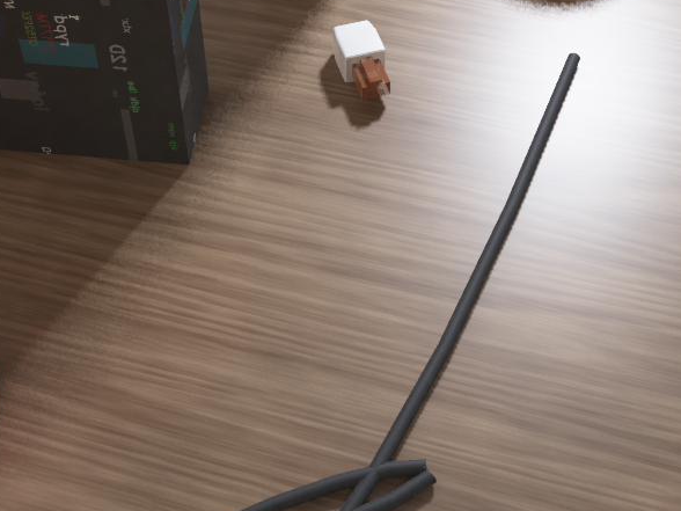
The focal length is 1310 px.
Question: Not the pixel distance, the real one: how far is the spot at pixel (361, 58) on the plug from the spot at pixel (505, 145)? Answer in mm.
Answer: about 68 mm

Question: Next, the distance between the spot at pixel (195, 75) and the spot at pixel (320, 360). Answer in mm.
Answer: about 128 mm

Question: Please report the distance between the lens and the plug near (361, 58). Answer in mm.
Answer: about 531 mm

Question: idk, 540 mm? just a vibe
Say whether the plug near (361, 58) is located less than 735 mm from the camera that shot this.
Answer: yep

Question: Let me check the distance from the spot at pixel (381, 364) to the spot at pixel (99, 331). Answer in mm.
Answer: about 100 mm

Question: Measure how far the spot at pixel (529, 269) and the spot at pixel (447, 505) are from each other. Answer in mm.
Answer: about 102 mm

